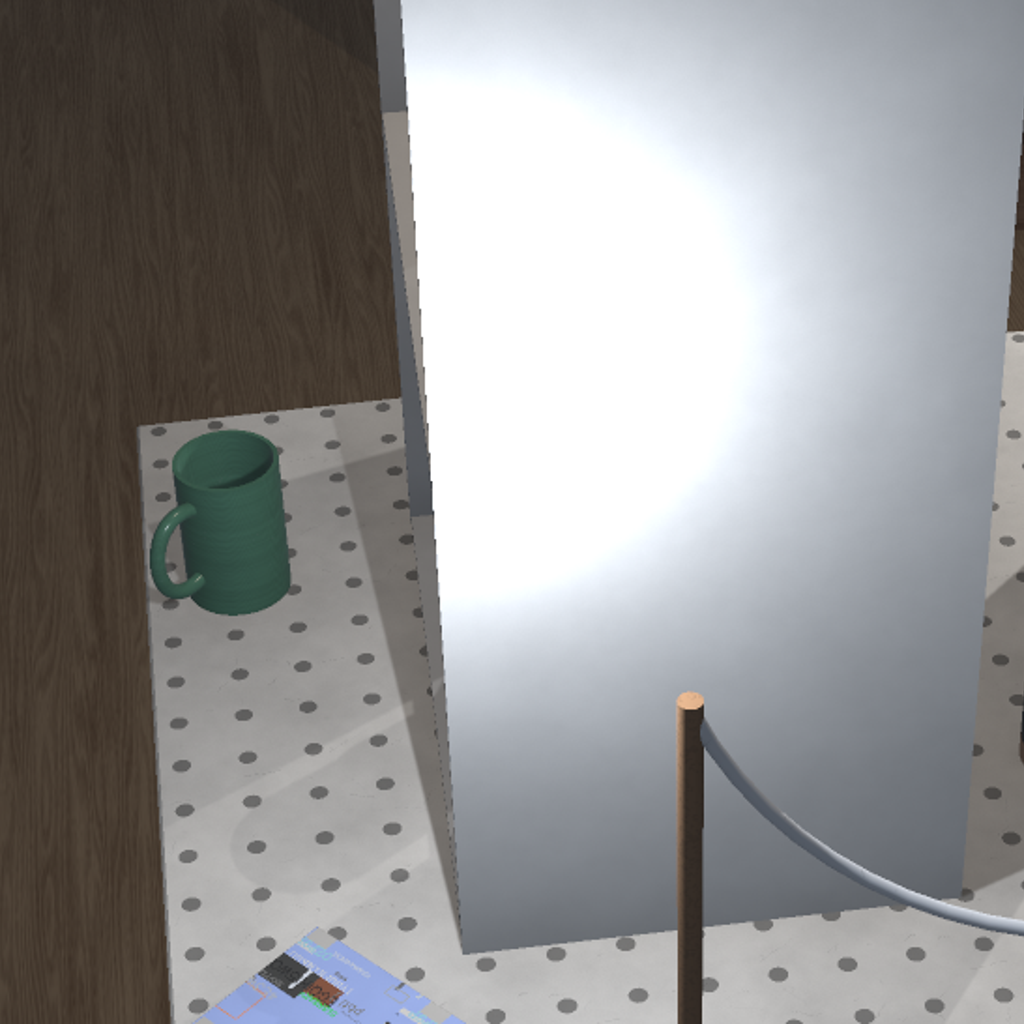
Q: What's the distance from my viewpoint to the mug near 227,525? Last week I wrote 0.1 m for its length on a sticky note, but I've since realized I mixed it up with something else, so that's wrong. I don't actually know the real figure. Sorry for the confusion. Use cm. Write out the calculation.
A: Physical span ~ 11.6 cm
Edge pixels: (208, 434), (224, 614)
Span in the image = sqrt((224 - 208)**2 + (614 - 434)**2) = 181 px
Focal length ~ 2780 px
Distance from the camera = focal length * physical span / span in the image = 2780 * 11.6 / 181 = 178.2 cm
